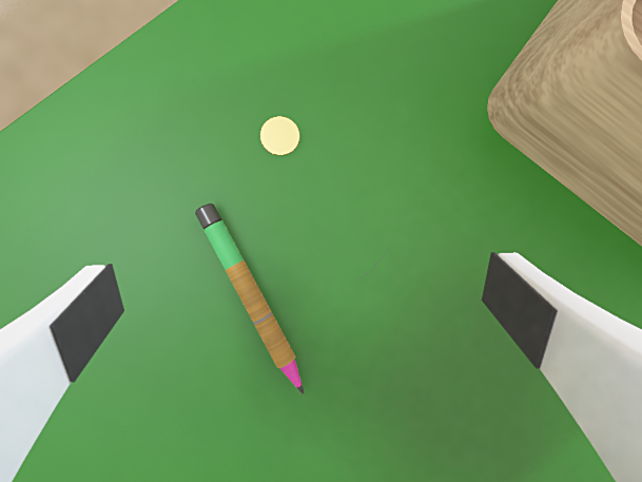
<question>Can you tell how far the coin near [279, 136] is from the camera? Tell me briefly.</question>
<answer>The coin near [279, 136] sits about 19.5 cm away.</answer>
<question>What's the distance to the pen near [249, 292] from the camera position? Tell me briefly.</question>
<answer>18.2 cm from the camera.</answer>
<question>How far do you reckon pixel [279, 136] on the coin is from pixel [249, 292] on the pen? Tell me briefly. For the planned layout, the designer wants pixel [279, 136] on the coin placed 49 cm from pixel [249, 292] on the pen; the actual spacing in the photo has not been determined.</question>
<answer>approx 8.5 cm</answer>
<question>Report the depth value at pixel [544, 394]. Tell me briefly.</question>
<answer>Looks like 21.4 cm.</answer>
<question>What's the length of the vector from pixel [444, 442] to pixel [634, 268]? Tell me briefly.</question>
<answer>Roughly 15 cm in a straight line.</answer>
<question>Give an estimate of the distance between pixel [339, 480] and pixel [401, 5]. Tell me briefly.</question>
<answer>Close to 26.5 cm.</answer>
